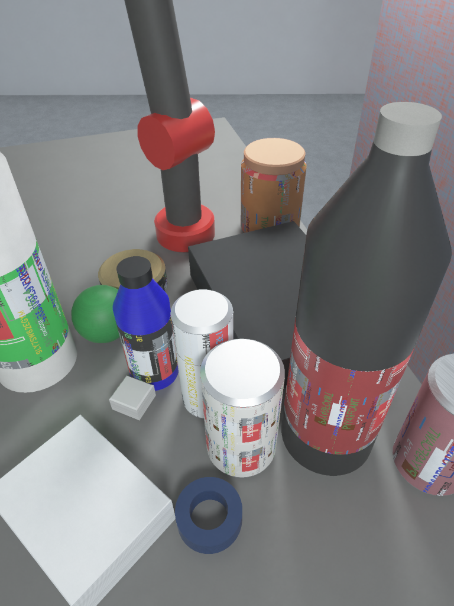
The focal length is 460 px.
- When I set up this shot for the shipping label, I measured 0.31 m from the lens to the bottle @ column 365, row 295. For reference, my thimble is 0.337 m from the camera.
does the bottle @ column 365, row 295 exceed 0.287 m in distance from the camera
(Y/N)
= Y
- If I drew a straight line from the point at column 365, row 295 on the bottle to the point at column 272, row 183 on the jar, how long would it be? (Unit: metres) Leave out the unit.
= 0.433
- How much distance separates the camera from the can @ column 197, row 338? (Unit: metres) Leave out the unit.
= 0.438
